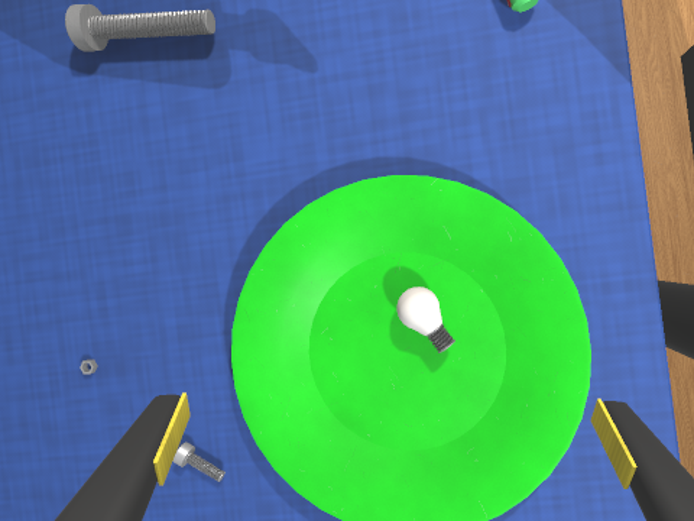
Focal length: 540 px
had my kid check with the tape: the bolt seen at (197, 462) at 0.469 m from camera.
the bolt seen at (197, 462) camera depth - 0.469 m
